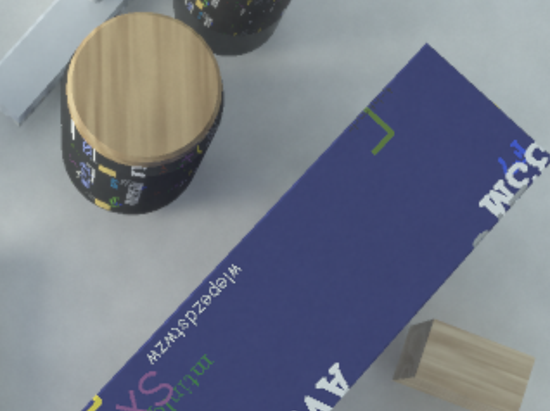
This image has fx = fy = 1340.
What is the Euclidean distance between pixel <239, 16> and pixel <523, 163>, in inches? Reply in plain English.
The distance is about 9.7 inches.

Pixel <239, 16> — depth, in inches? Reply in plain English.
Its depth is about 25.9 inches.

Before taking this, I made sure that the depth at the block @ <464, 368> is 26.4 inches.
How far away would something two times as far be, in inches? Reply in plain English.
That would be 52.8 inches.

